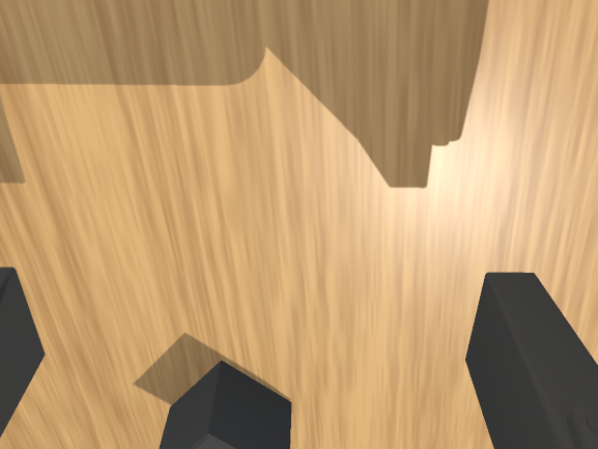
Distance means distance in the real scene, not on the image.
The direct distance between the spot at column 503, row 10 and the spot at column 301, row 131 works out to 2 in.
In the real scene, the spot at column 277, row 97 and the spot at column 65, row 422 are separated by 5.4 in, point to point.
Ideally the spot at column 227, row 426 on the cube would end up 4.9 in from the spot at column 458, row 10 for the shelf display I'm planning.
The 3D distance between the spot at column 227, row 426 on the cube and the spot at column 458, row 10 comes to 4.8 in.
